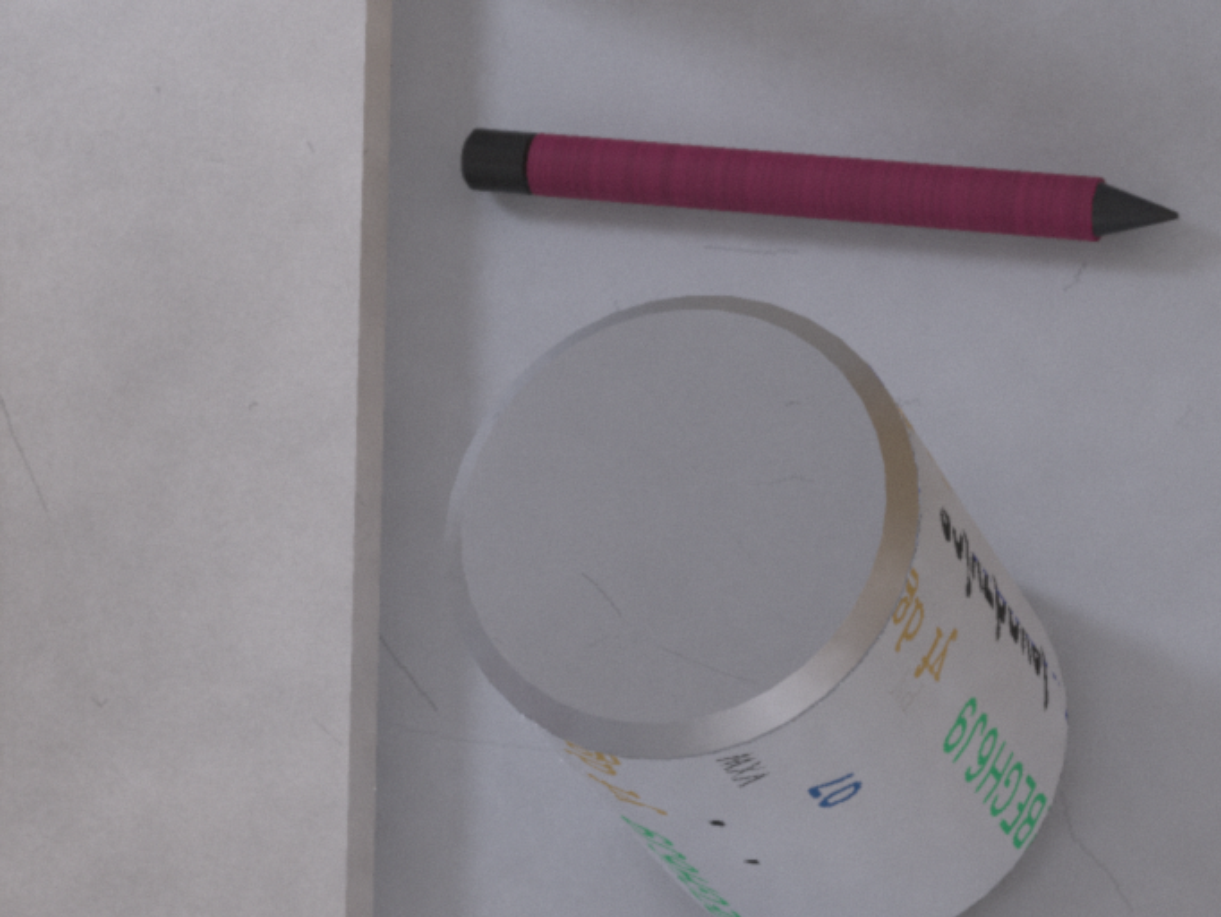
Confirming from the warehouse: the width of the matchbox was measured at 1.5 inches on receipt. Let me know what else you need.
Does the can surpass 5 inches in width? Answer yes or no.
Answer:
No.
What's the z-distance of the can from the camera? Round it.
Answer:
34 inches.
